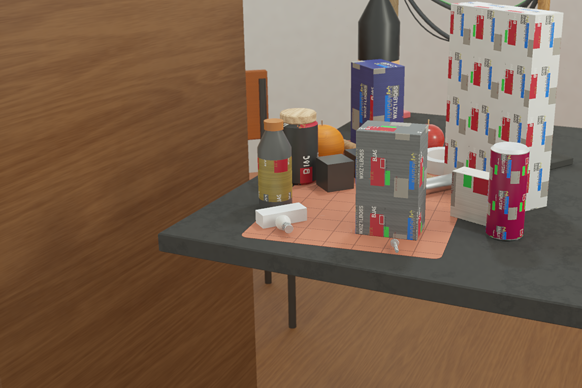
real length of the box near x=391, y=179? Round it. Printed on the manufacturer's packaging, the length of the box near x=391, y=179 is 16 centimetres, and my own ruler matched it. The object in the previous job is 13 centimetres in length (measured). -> 16 centimetres.
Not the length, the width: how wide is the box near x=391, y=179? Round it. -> 10 centimetres.
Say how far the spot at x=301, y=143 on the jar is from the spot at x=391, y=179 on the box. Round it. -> 26 centimetres.
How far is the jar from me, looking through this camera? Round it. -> 131 centimetres.
